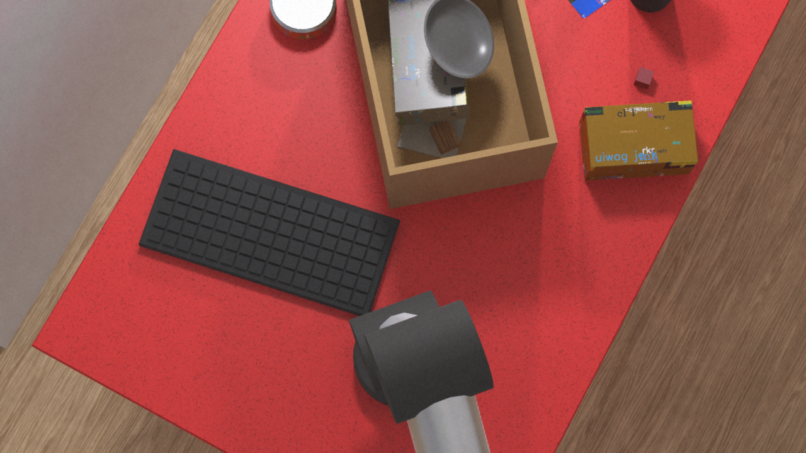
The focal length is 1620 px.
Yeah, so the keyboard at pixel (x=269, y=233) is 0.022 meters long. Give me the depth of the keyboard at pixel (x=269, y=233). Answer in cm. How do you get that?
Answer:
0.022 meters can't be right, so I'll go by the picture.
Actual span ≈ 30.0 cm
Opposite edges: (155, 196), (383, 269)
Apparent span = √((383 - 155)² + (269 - 196)²) = 239 px
Depth = focal length × actual span / apparent span = 1620 × 30.0 / 239 = 203.3 cm
